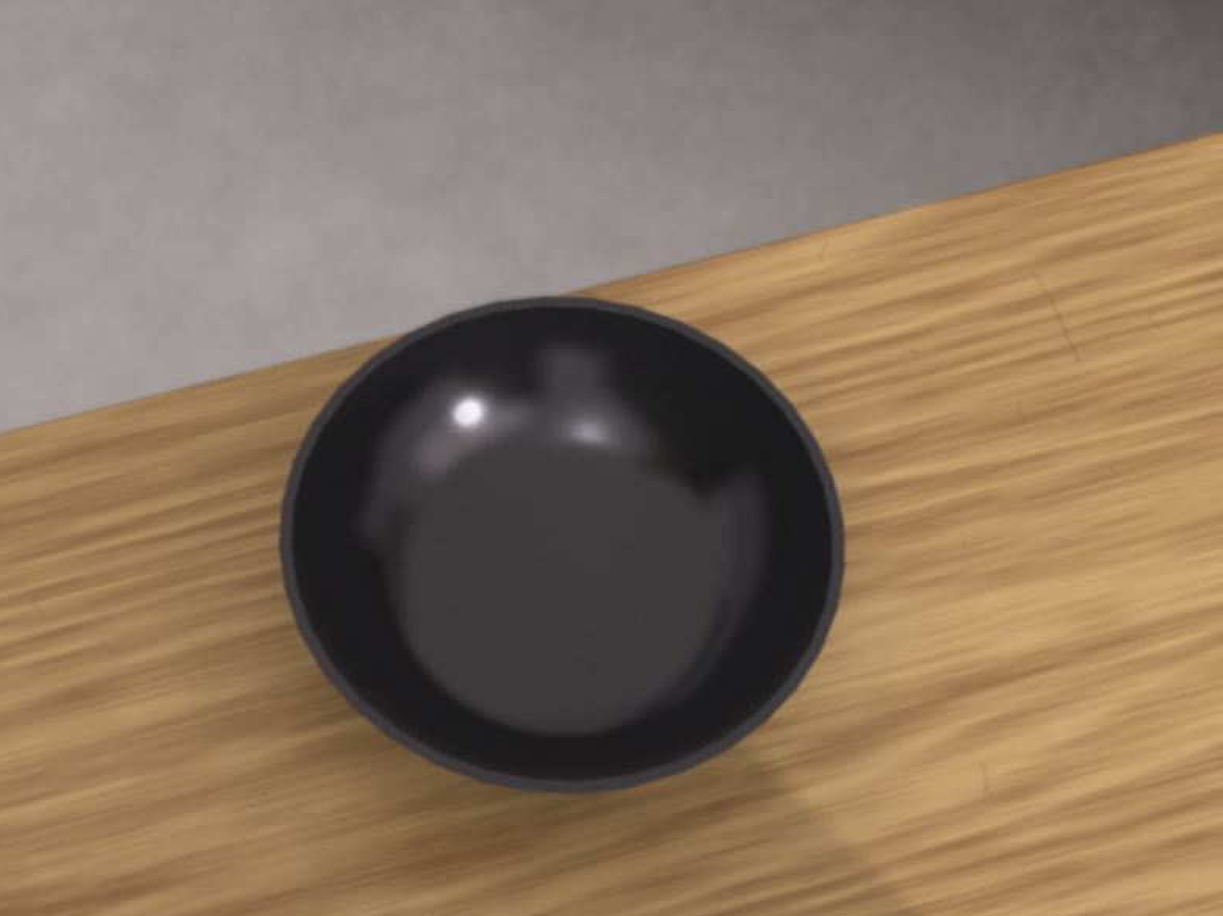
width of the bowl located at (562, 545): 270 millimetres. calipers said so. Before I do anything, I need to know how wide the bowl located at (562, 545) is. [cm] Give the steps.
Actual size = 27.0 cm, as given
There's nothing to calculate: the width is 27.0 cm.
